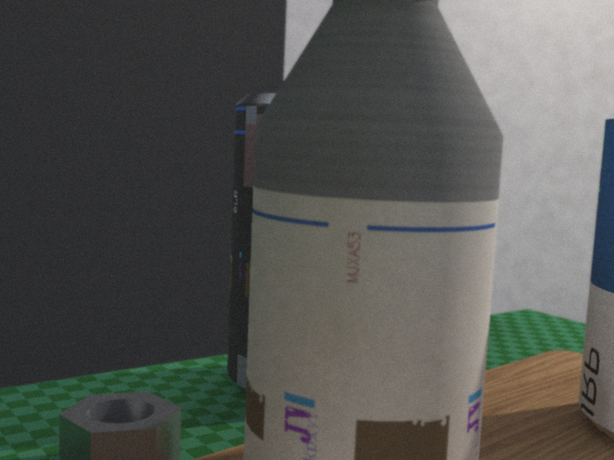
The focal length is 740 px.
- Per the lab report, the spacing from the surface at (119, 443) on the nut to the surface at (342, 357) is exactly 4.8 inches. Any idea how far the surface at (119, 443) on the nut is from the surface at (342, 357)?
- 4.8 inches
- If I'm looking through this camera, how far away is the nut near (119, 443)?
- about 11.8 inches
